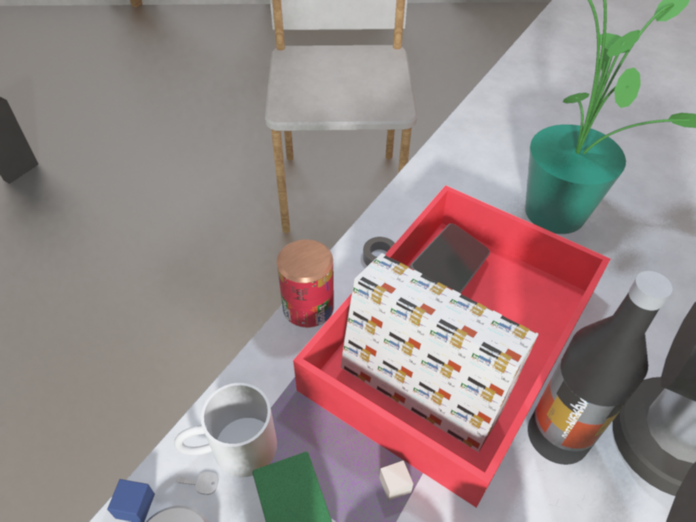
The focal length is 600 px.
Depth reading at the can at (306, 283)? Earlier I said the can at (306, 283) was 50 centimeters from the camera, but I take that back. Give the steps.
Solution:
Physical size ~ 7.0 cm
Edge pixels: (279, 283), (333, 282)
Apparent size = sqrt((333 - 279)**2 + (283 - 282)**2) = 54 px
Distance = focal length * physical size / apparent size = 600 * 7.0 / 54 = 77.8 cm
